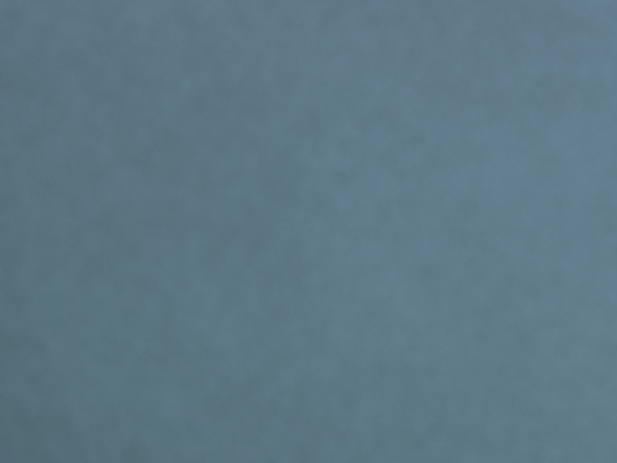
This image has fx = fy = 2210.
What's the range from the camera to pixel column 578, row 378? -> Somewhere near 336 mm.
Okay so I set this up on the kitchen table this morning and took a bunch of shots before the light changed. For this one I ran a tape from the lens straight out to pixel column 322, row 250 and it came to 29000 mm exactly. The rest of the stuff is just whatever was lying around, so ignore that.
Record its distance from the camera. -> Roughly 360 mm. The 29000 mm figure must have the wrong number or unit.
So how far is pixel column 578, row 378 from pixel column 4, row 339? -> Approximately 137 mm.
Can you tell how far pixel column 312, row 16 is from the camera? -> Roughly 338 mm.
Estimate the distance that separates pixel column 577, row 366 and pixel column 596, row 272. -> Estimated: 18 mm.
